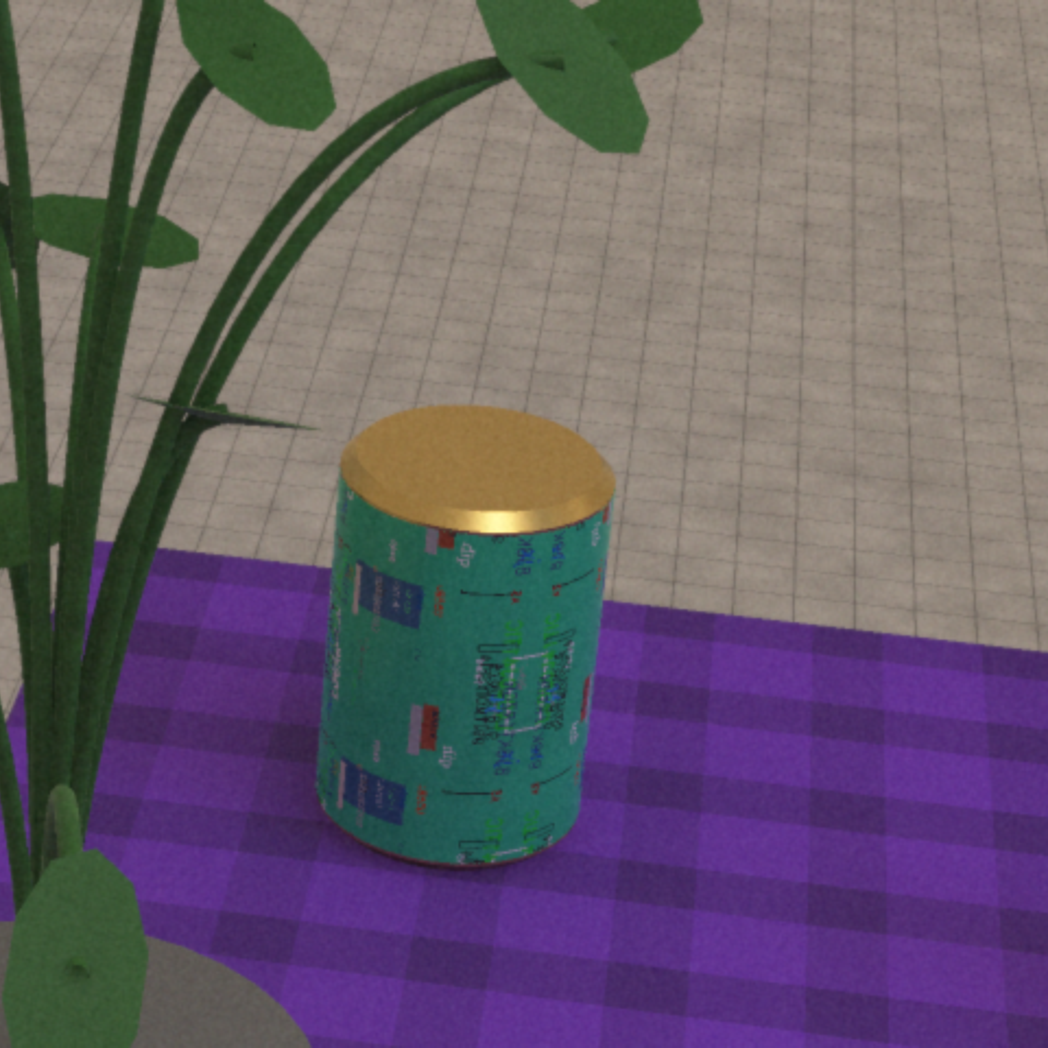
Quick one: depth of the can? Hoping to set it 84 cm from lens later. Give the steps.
Real size: about 7.2 cm
Opposite edges: (328, 624), (595, 651)
Size in pixels = sqrt((595 - 328)^2 + (651 - 624)^2) = 268 px
Focal length: about 3640 px
Distance = focal length * real size / size in pixels = 3640 * 7.2 / 268 = 97.8 cm
